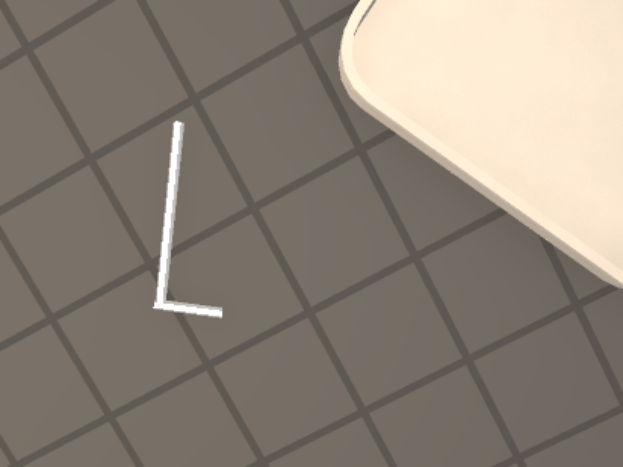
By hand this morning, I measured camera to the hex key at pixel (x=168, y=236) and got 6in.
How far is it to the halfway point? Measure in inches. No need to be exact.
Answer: 3in
